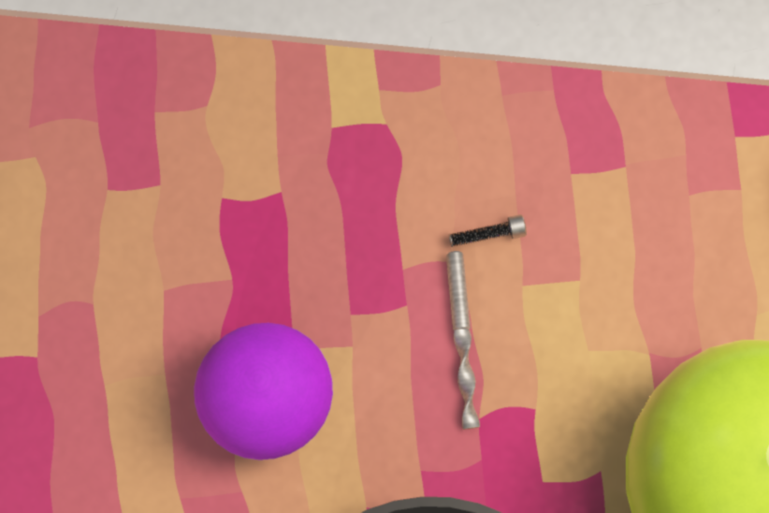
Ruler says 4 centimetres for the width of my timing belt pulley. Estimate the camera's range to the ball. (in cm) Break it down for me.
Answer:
Actual span ~ 4.2 cm
Opposite edges: (201, 422), (326, 360)
Span in the image = sqrt((326 - 201)**2 + (422 - 360)**2) = 140 px
Focal length ~ 1660 px
Distance from the camera = focal length * actual span / span in the image = 1660 * 4.2 / 140 = 49.8 cm
